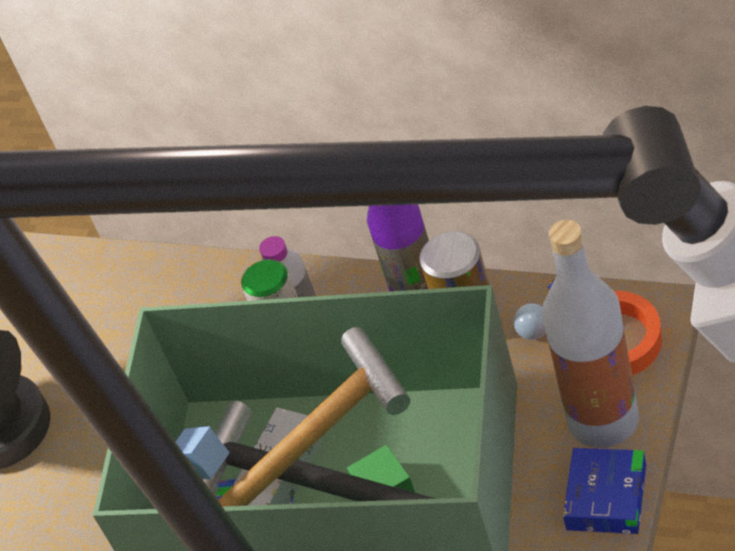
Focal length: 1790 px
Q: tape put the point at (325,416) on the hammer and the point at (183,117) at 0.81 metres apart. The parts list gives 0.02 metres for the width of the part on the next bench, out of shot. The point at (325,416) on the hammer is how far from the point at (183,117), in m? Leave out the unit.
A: 0.81
